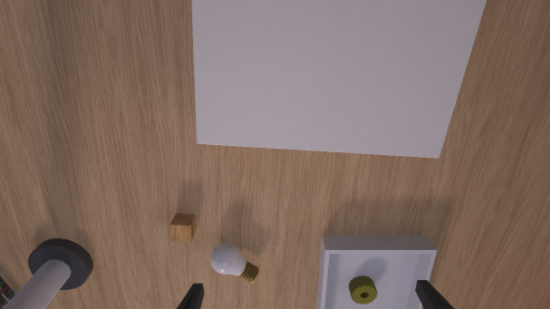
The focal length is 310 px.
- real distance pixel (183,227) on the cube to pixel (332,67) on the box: 30.2 cm
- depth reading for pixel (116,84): 38.9 cm
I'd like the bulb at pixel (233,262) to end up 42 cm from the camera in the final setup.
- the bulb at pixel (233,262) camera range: 45.4 cm
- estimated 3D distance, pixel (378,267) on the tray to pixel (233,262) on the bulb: 23.8 cm
